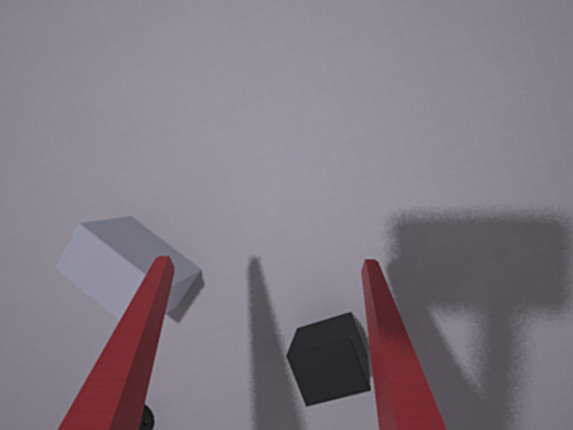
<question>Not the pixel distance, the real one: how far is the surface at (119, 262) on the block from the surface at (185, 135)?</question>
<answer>8.8 cm</answer>
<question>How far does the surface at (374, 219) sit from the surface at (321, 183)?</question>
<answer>3.8 cm</answer>
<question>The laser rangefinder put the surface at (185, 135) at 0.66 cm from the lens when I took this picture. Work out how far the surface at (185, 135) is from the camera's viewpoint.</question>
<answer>It looks closer to 21.9 cm, so I'd double-check that 0.66 cm.</answer>
